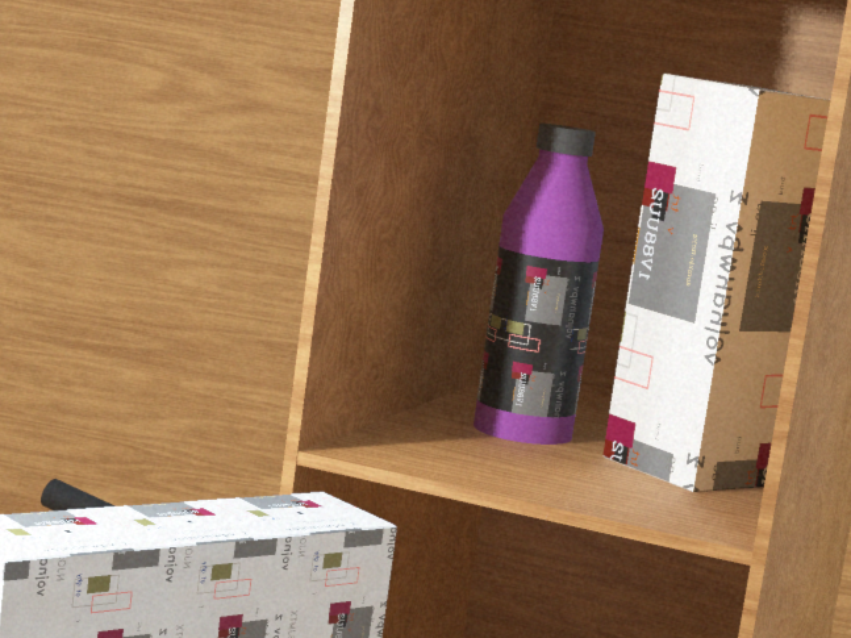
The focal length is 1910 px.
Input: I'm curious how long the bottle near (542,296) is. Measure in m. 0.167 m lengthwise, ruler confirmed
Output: 0.167 m
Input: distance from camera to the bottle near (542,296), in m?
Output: 1.002 m
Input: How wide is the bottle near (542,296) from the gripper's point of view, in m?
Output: 0.052 m
